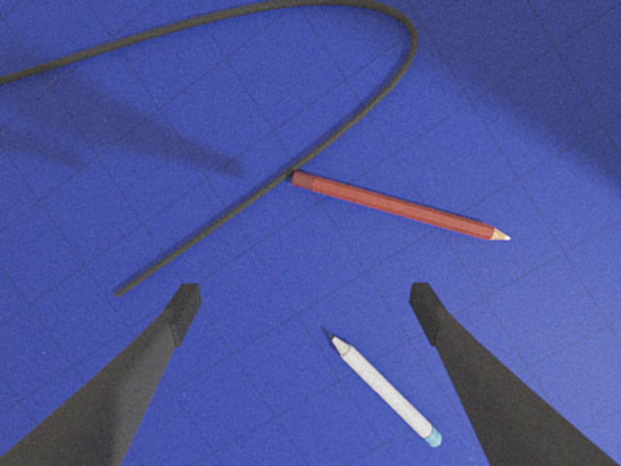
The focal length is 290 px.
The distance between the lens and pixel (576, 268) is 187 mm.
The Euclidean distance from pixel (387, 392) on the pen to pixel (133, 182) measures 231 mm.
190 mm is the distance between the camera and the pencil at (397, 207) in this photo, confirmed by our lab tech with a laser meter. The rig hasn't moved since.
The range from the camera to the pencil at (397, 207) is 190 mm.
